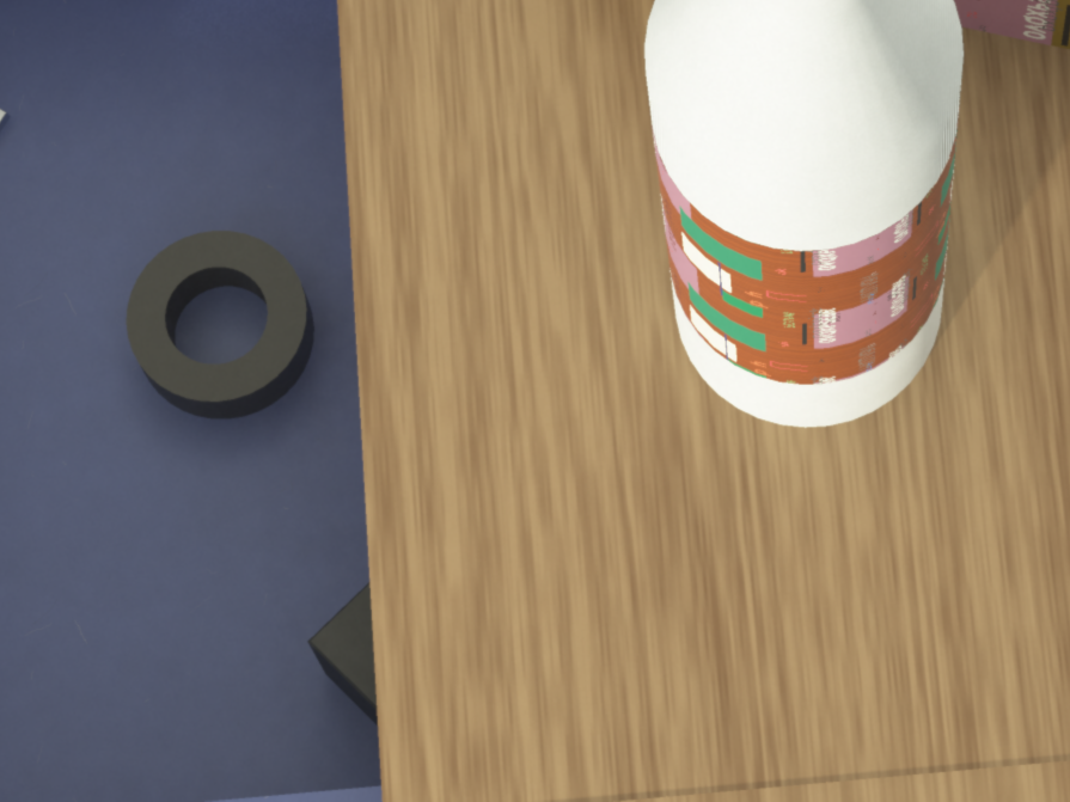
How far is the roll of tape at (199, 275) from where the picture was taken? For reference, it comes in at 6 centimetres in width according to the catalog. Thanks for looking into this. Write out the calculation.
Real size ≈ 6.0 cm (from the question)
Opposite edges: (139, 365), (301, 284)
Apparent size = √((301 − 139)² + (365 − 284)²) = 181 px
Focal length ≈ 3840 px
Depth = focal length × real size / apparent size = 3840 × 6.0 / 181 = 127.3 cm
